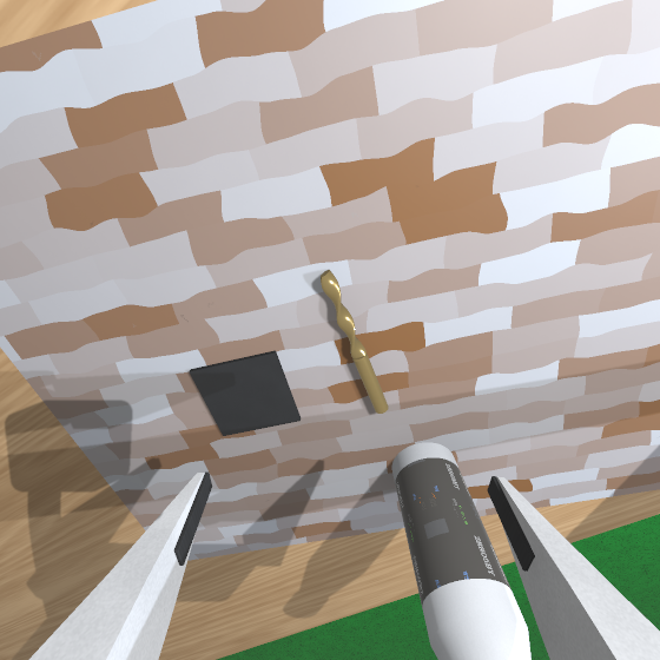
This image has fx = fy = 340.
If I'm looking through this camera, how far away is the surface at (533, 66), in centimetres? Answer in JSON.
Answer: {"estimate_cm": 15.4}
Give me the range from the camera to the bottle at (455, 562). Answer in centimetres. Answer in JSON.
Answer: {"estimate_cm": 18.7}
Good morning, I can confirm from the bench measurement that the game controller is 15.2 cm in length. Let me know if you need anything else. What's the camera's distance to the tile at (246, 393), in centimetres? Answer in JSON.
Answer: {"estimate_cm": 23.4}
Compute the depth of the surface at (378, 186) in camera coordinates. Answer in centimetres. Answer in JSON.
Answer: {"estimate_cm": 17.7}
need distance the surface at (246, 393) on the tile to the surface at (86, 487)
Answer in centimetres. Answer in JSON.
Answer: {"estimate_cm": 17.7}
